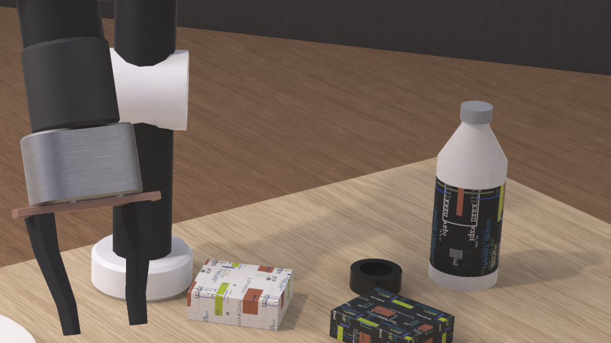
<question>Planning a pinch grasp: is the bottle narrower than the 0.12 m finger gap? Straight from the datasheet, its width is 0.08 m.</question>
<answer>Yep.</answer>
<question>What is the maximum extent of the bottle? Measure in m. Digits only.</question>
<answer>0.22</answer>
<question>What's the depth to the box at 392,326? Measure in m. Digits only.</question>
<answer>1.96</answer>
